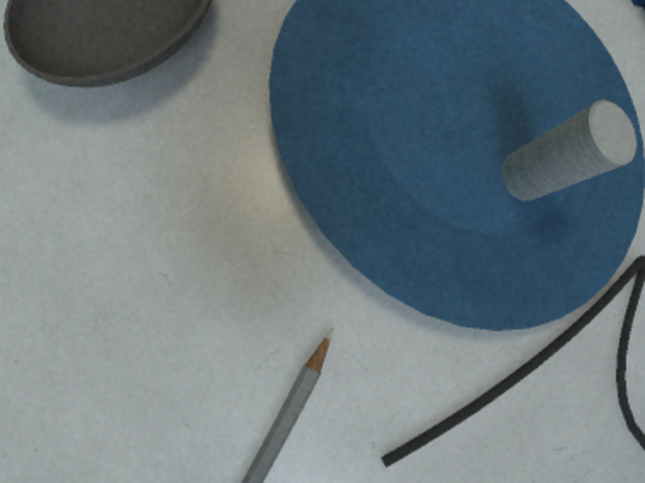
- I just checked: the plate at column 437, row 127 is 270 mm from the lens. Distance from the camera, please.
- 270 mm.
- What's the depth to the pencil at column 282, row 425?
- 232 mm.
